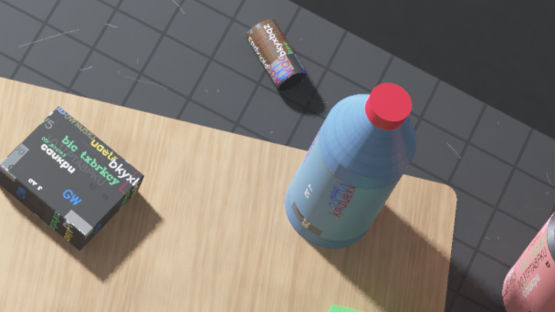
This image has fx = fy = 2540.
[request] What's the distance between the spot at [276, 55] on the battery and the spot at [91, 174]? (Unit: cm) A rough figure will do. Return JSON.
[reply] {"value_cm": 18}
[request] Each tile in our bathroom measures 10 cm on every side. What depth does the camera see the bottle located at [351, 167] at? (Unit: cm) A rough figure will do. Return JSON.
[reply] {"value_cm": 178}
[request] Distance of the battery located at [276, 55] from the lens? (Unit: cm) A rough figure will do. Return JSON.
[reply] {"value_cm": 192}
